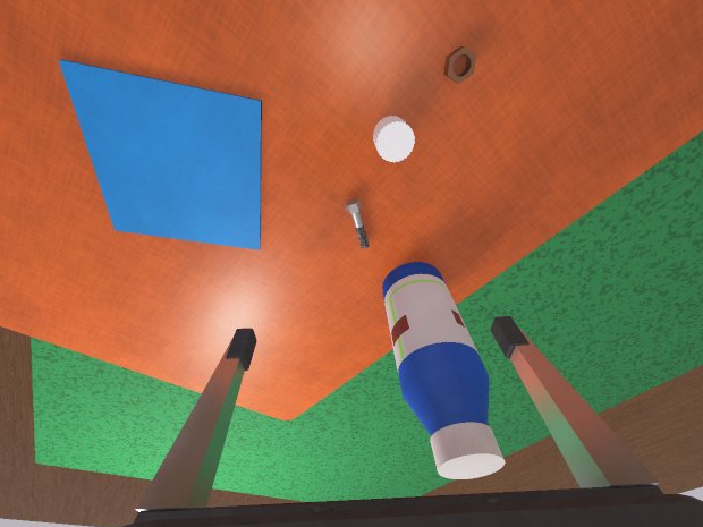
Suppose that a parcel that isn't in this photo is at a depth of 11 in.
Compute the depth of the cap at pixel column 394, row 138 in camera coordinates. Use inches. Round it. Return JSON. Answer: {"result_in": 6}
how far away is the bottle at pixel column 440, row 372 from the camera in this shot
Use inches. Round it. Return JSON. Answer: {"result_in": 6}
